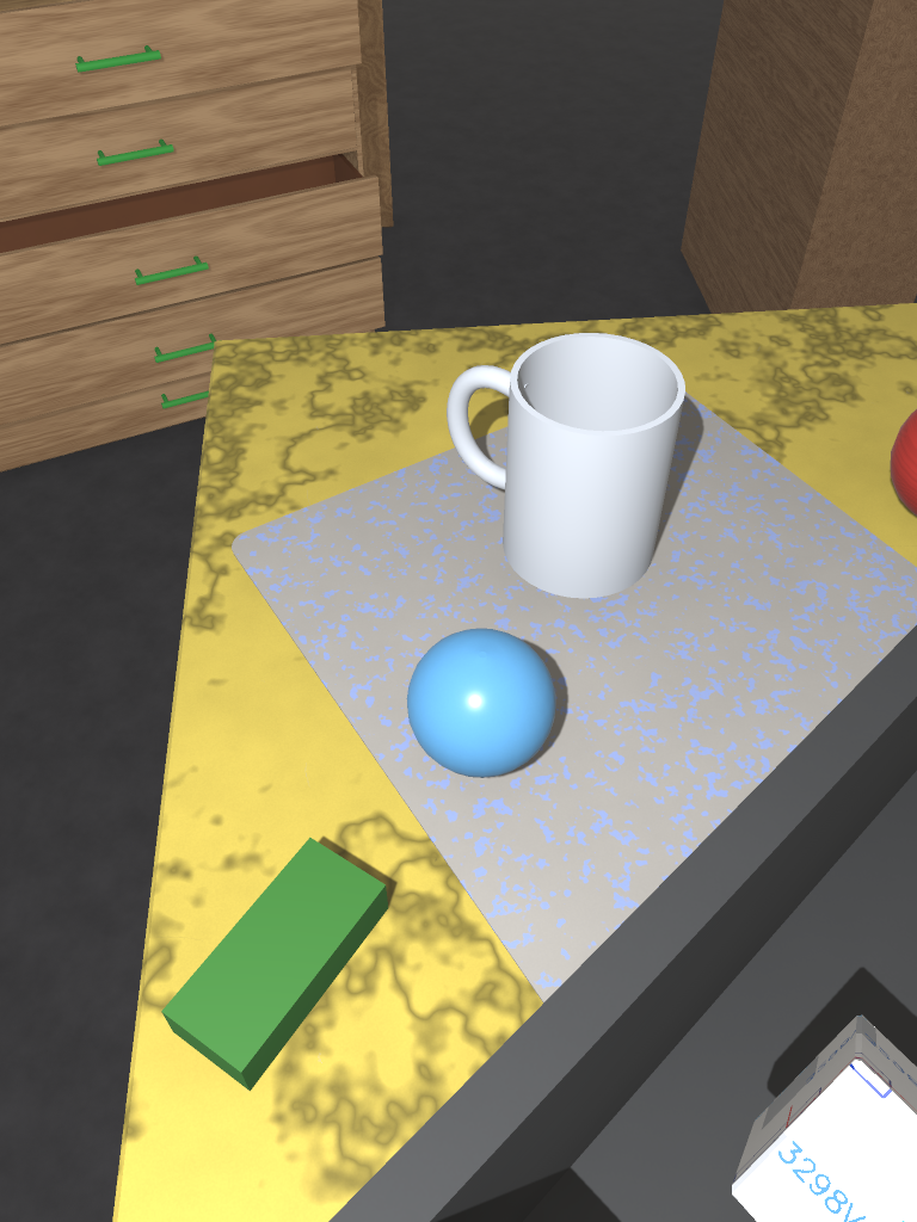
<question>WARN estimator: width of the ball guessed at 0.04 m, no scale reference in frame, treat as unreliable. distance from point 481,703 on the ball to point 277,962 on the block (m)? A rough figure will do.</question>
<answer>0.11</answer>
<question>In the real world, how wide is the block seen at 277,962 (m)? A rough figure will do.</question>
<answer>0.04</answer>
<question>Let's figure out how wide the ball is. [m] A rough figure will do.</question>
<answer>0.05</answer>
